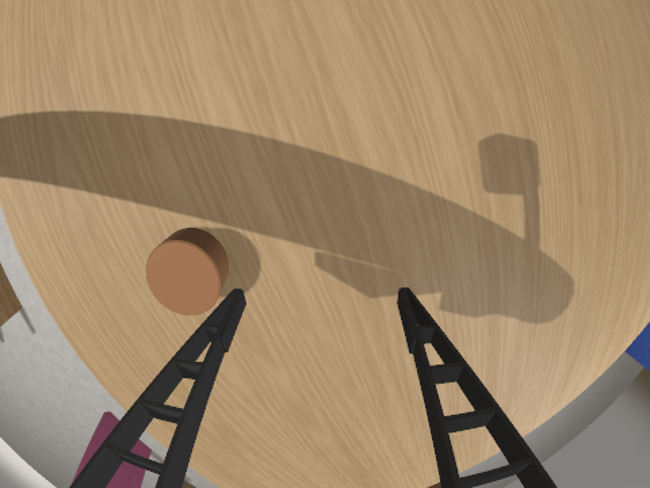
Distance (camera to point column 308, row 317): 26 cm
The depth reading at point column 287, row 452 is 33.1 cm.
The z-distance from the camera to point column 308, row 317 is 26 cm.
